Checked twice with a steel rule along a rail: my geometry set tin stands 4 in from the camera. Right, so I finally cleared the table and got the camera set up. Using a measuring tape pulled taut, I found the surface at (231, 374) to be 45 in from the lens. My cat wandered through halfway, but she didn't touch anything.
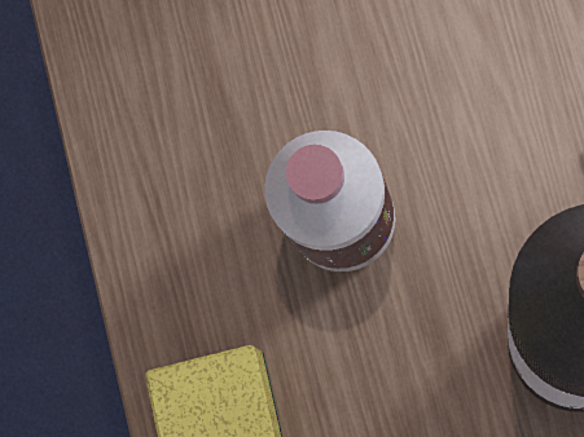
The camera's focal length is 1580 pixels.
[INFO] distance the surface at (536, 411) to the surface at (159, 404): 11 in.
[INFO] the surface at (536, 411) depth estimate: 45 in.
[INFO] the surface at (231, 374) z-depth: 45 in.
